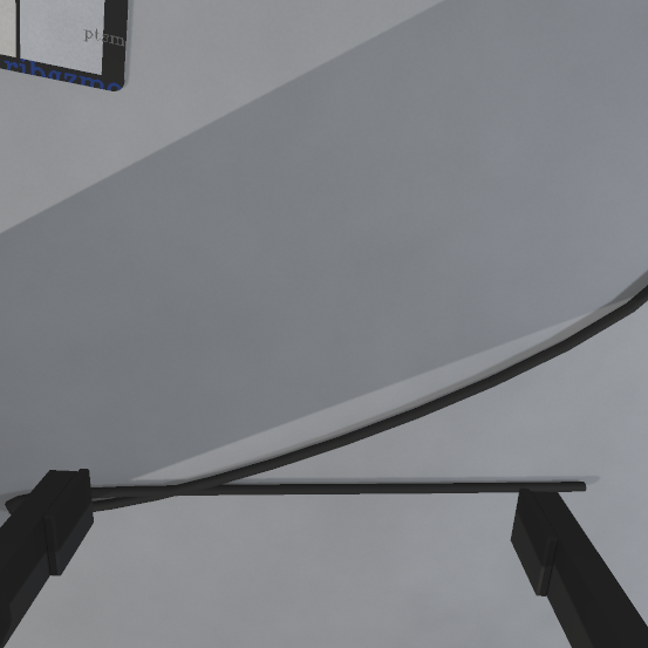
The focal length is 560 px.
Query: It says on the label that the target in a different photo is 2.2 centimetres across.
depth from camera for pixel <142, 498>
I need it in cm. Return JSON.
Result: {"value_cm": 21.9}
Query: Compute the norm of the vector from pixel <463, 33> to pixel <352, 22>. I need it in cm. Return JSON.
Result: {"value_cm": 3.3}
